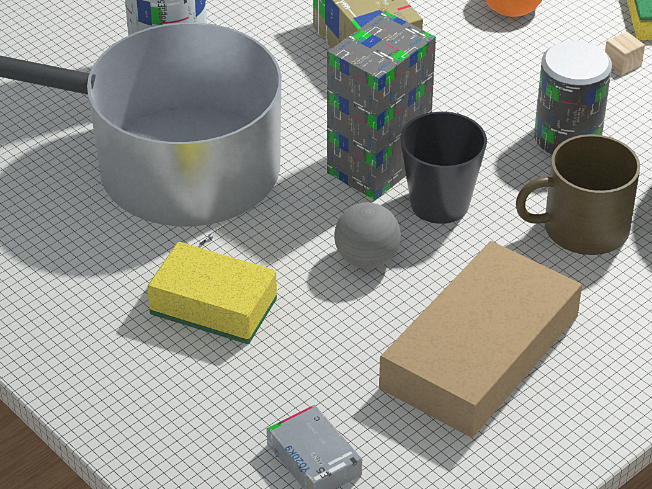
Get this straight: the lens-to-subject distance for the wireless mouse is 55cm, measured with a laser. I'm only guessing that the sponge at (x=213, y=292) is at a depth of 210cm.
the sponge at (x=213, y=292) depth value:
175cm.
